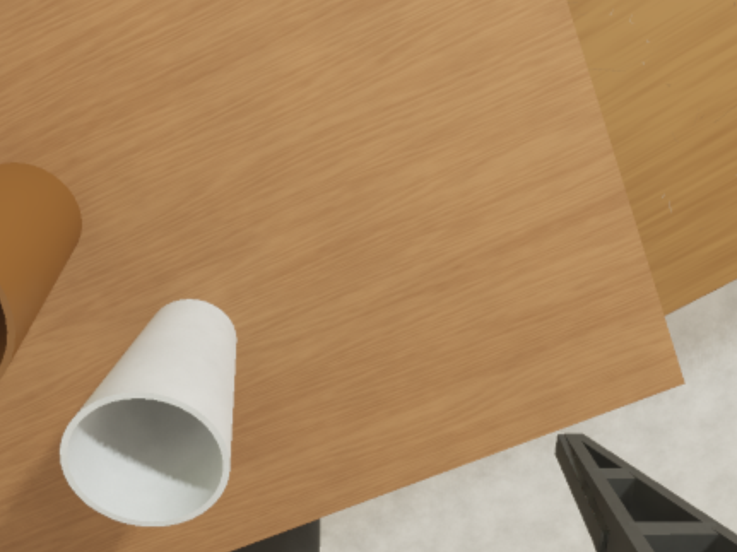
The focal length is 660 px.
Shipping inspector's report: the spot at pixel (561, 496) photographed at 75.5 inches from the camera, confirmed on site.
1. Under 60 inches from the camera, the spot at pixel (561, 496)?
no
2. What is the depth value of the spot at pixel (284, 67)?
That's 16.6 inches.
